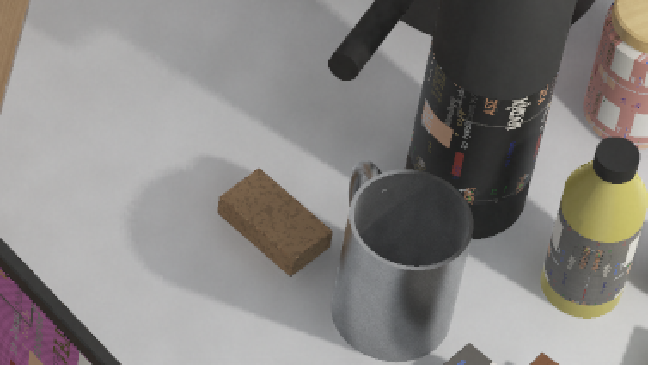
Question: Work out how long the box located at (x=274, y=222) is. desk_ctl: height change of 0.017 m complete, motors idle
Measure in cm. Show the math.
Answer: Distance ≈ 250.9 cm
Edges: (234, 186), (315, 257)
Span in the image = √((315 - 234)² + (257 - 186)²) = 108 px
Focal length ≈ 3650 px
Actual span = distance × span in the image / focal length = 250.9 × 108 / 3650 = 7.4 cm
